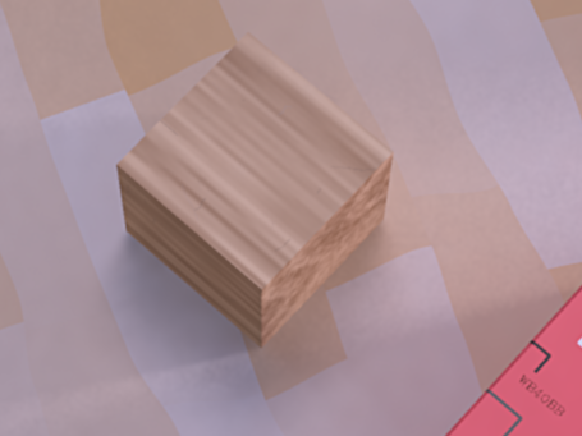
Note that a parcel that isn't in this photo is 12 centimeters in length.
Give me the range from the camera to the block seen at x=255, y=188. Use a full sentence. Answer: Seen from the camera, the block seen at x=255, y=188 lies at a depth of 53.1 centimeters.
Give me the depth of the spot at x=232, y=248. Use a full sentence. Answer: The distance between the lens and the spot at x=232, y=248 is 52.7 centimeters.
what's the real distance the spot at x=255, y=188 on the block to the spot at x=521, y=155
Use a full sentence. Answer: As the crow flies, the spot at x=255, y=188 on the block to the spot at x=521, y=155 is 8 centimeters.
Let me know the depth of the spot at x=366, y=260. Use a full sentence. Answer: The distance between the lens and the spot at x=366, y=260 is 57.2 centimeters.
